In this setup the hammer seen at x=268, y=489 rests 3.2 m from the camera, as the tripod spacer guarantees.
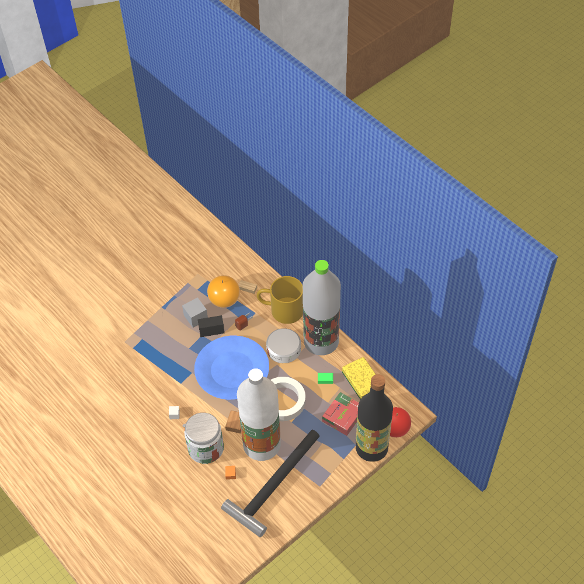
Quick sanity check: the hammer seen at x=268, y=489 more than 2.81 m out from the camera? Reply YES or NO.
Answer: YES
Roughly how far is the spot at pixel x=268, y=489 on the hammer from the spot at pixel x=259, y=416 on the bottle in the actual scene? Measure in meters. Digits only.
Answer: 0.28
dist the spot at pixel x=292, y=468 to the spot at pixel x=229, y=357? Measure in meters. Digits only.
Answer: 0.47
